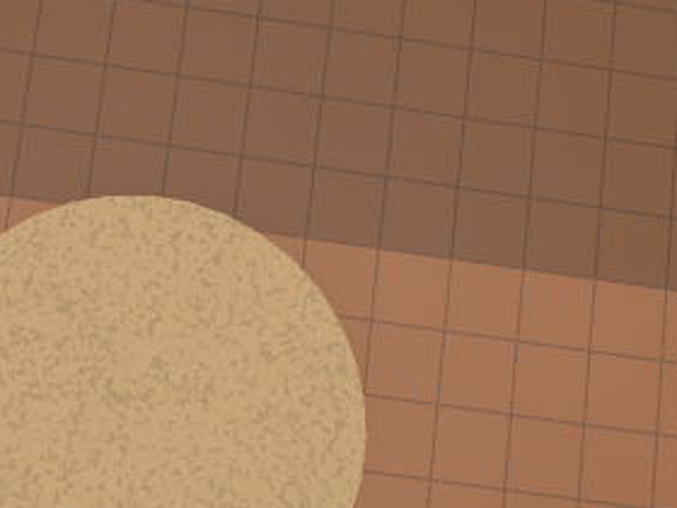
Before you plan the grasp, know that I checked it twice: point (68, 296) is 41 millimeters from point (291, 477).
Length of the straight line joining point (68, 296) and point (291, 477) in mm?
41 millimeters
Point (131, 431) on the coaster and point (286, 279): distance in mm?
32 millimeters
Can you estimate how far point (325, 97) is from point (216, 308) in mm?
37 millimeters
